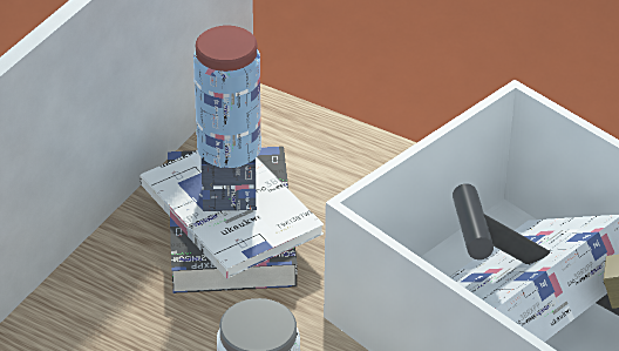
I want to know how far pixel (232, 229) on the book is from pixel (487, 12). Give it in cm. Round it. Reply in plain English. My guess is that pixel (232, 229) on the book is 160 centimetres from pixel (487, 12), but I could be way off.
The distance is about 191 centimetres.
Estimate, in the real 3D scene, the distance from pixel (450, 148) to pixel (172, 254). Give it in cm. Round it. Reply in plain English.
Approximately 33 centimetres.
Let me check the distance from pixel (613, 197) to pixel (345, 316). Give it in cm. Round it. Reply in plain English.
I'd say 32 centimetres.
